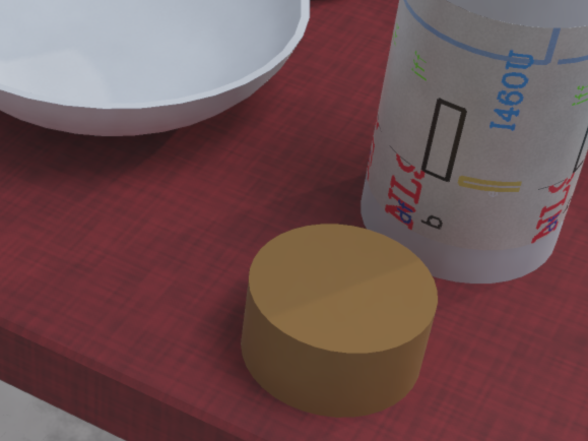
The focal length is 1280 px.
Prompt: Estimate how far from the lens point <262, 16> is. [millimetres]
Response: About 514 mm

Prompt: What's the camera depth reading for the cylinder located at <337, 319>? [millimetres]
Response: About 374 mm

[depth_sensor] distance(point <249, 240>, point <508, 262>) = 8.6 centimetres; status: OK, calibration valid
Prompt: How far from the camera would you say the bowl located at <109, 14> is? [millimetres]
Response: About 531 mm

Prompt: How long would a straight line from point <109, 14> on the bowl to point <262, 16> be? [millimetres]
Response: About 67 mm

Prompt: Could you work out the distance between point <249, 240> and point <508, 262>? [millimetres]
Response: 86 mm

